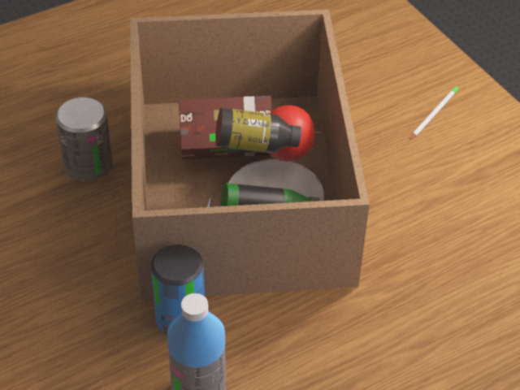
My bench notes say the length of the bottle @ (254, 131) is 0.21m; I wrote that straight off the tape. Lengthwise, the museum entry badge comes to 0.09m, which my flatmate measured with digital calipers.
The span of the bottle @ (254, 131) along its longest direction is 0.21m.
